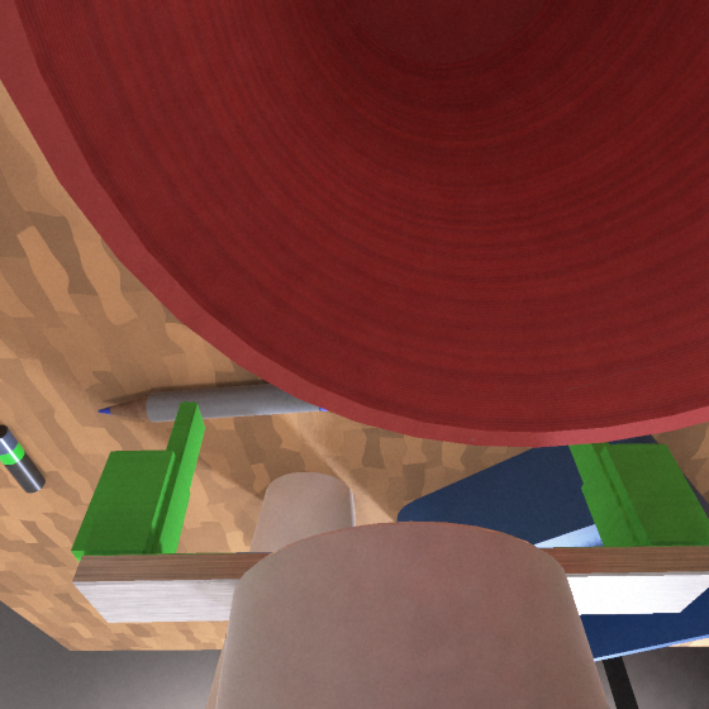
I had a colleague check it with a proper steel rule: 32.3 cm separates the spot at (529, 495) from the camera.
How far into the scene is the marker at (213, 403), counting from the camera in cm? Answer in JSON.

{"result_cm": 29.2}

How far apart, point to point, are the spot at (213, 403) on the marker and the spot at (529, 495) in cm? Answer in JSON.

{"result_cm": 20.4}

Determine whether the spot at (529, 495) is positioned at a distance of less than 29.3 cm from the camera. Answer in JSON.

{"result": false}

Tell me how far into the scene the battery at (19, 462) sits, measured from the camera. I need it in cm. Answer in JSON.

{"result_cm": 34.3}

